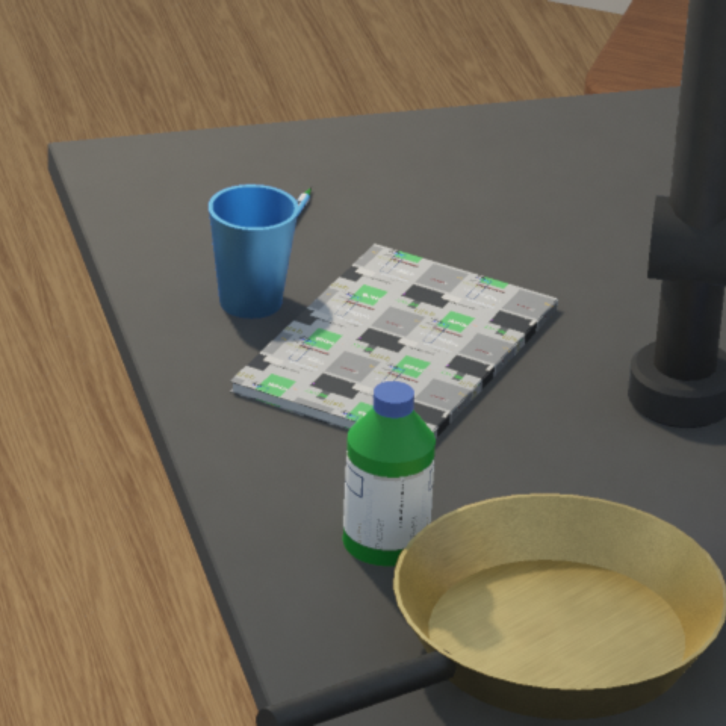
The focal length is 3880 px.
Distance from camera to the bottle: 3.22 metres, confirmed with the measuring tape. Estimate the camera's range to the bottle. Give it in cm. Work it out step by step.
Distance from the camera ≈ 322.0 cm (from the question)
There's nothing to calculate: the depth is 322.0 cm.
